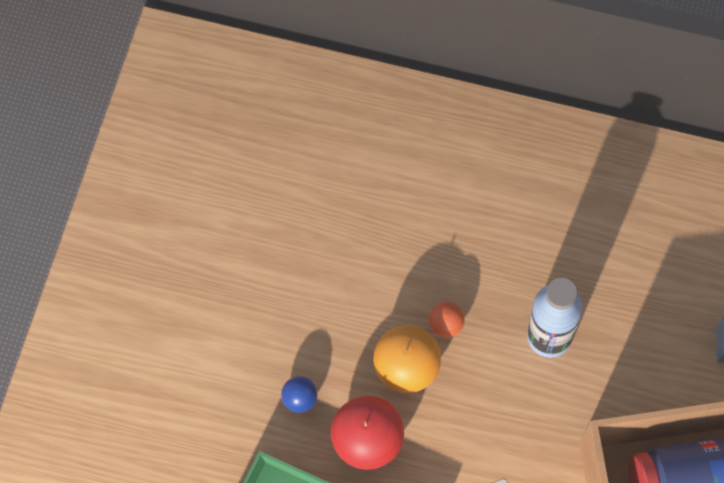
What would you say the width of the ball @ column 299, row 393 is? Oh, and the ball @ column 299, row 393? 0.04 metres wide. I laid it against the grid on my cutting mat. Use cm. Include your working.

Actual span = 4.0 cm (as stated)
There's nothing to calculate: the width is 4.0 cm.
